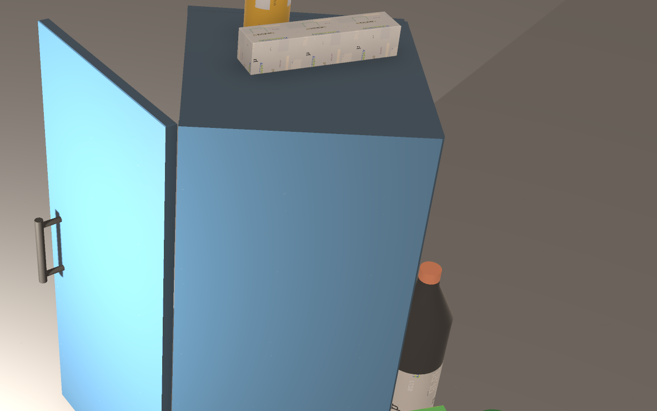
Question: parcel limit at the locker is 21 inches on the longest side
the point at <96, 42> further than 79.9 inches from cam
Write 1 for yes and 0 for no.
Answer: 1

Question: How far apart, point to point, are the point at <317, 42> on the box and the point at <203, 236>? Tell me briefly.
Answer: I get 9.9 inches.

